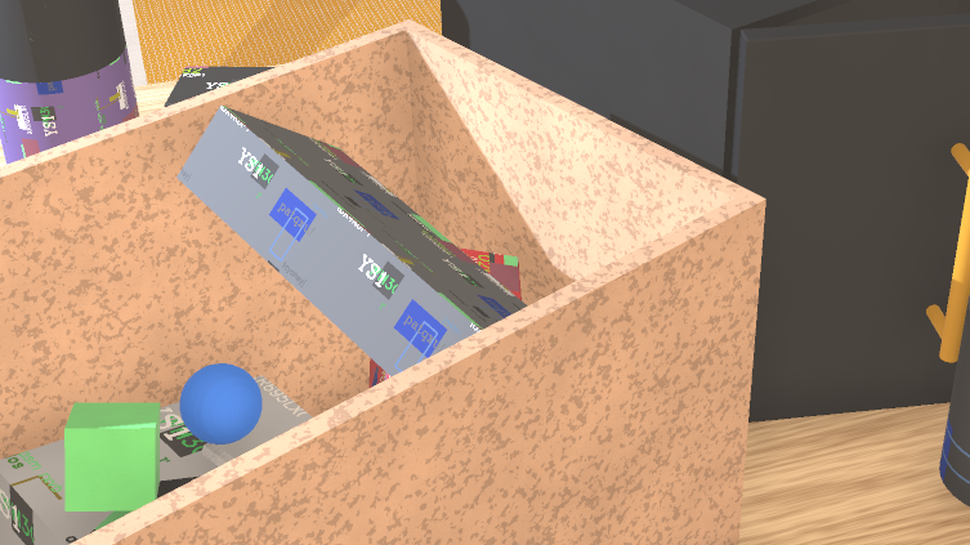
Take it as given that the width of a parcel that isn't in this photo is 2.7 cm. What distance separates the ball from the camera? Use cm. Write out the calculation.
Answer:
Actual size ≈ 3.9 cm
Edge pixels: (180, 403), (262, 403)
Apparent size = 262 - 180 = 82 px
Focal length ≈ 1510 px
Distance from the camera = focal length * actual size / apparent size = 1510 * 3.9 / 82 = 71.8 cm
